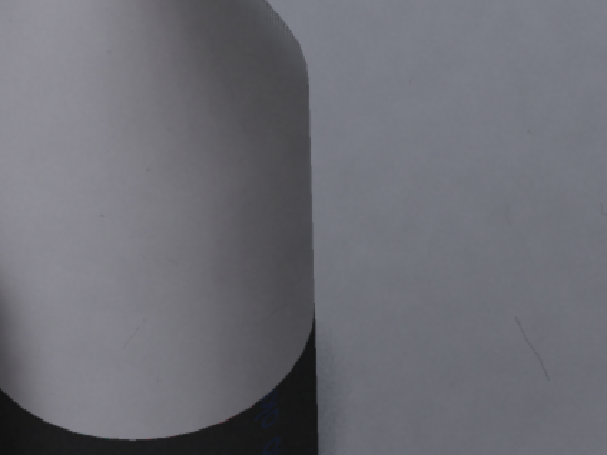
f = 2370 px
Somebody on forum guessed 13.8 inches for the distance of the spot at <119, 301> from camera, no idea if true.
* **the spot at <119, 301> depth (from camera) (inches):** 21.5
